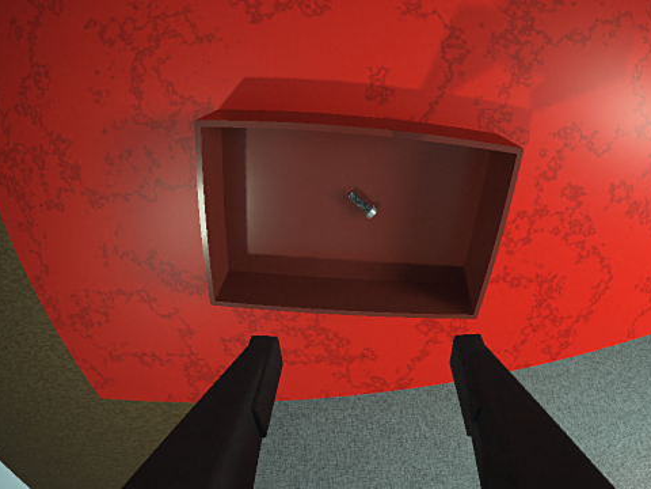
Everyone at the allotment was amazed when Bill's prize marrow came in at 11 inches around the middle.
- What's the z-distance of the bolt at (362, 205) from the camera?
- Estimated at 10.7 inches.
